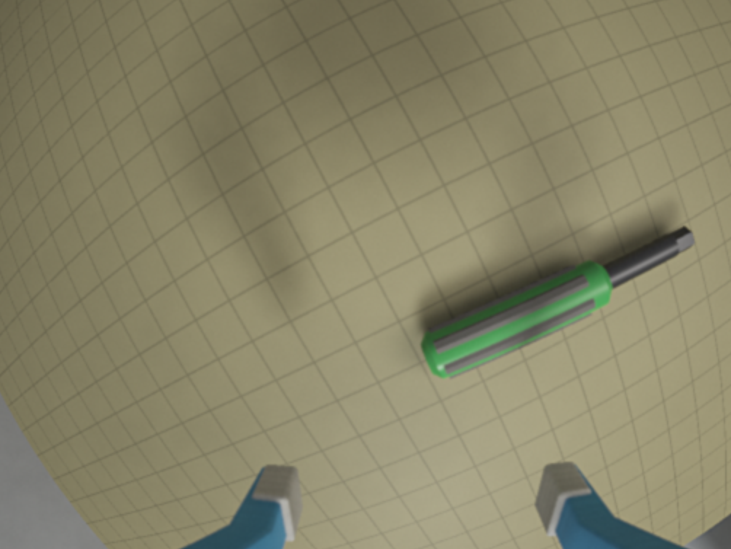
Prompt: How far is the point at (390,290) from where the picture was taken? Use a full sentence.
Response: Along the camera's viewing axis, the point at (390,290) is 15.3 cm out.

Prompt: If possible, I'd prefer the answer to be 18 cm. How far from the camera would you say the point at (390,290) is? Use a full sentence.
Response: Seen from the camera, the point at (390,290) lies at a depth of 15.3 cm.

